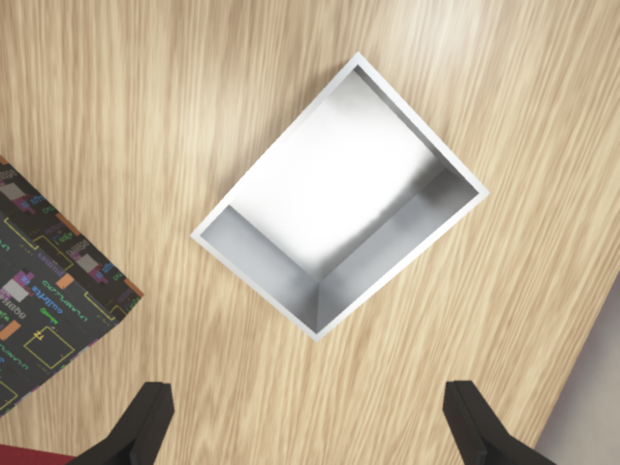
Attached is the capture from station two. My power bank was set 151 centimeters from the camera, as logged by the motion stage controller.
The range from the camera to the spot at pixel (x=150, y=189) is 30 centimeters.
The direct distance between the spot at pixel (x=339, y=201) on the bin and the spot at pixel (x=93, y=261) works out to 18 centimeters.
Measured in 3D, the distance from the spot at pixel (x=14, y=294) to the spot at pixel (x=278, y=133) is 21 centimeters.
